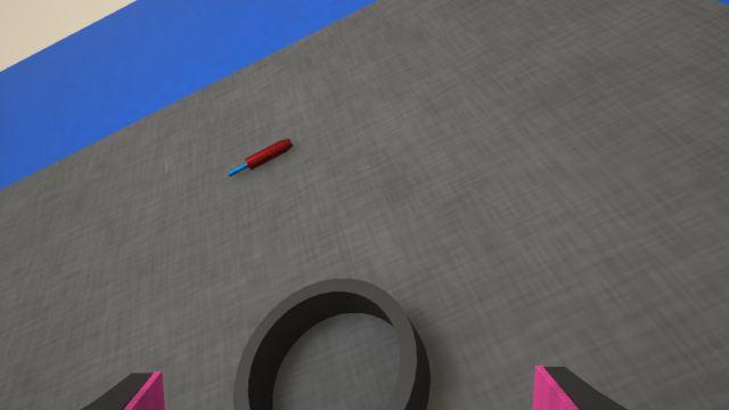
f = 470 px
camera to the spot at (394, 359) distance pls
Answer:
0.231 m
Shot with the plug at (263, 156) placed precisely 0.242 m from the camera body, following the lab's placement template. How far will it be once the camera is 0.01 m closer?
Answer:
0.232 m
